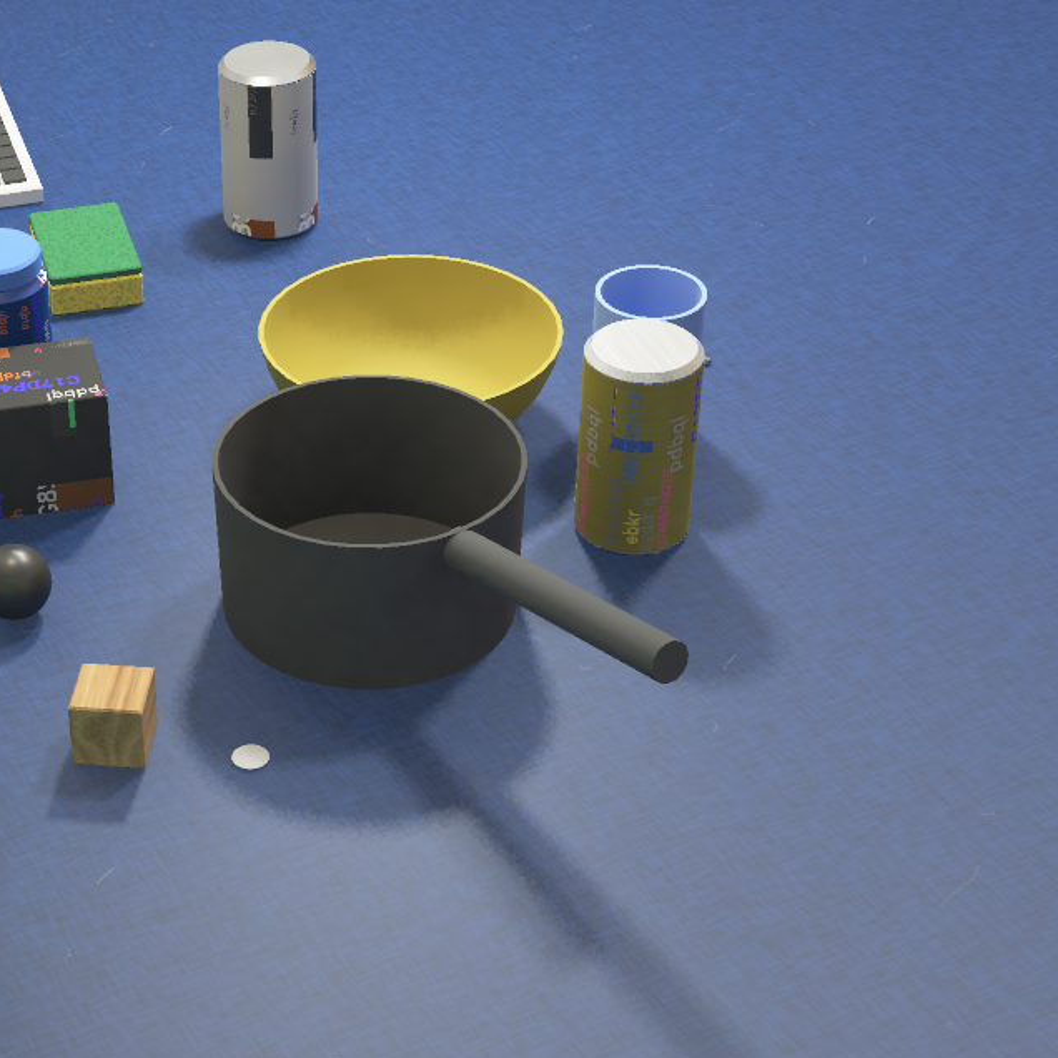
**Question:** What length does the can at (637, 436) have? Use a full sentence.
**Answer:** The true length of the can at (637, 436), not its pixel size, is 0.13 metres.

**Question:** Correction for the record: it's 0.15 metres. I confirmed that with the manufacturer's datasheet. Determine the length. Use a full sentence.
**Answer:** The true length of the can at (637, 436), not its pixel size, is 0.15 metres.

